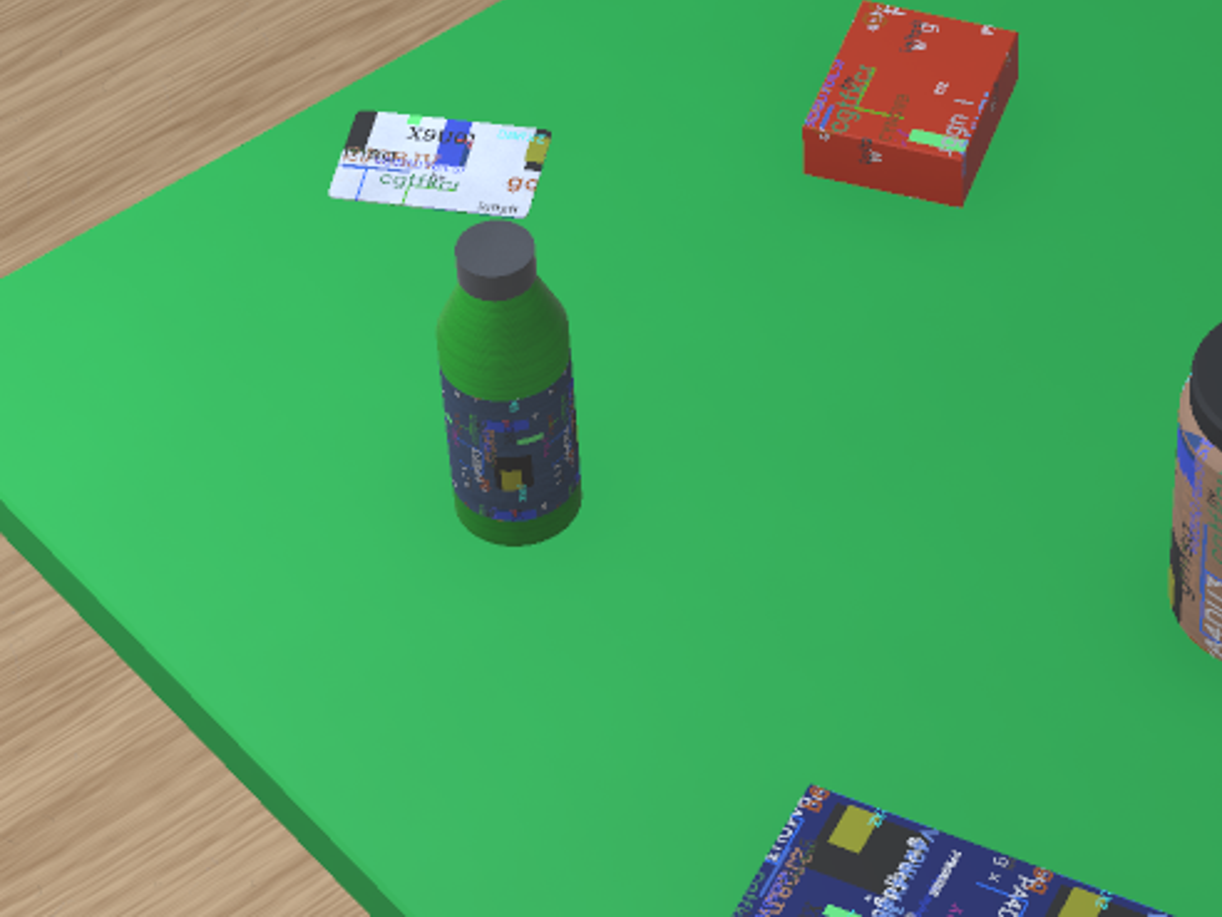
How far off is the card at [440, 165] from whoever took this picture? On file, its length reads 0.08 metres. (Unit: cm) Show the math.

Real size ≈ 8.0 cm (as stated)
Edge pixels: (343, 153), (538, 174)
Size in pixels = √((538 - 343)² + (174 - 153)²) = 196 px
Focal length ≈ 4500 px
Depth = focal length × real size / size in pixels = 4500 × 8.0 / 196 = 183.7 cm
